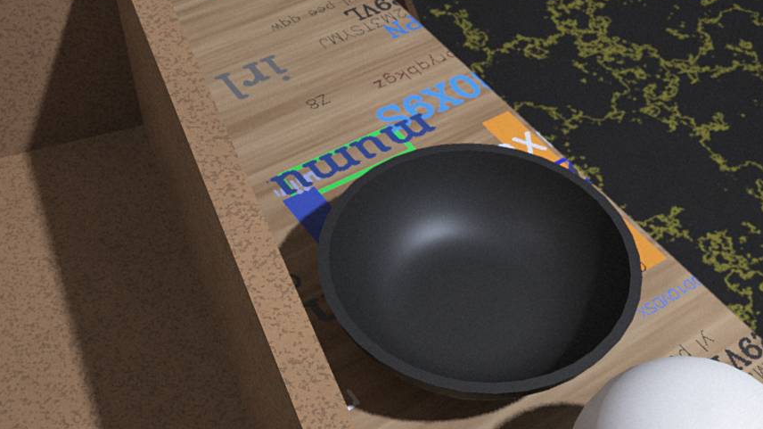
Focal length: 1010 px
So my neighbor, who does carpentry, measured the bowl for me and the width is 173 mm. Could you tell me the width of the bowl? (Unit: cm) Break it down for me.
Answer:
Actual size = 17.3 cm (given)
No estimate is needed, so the answer is 17.3 cm.
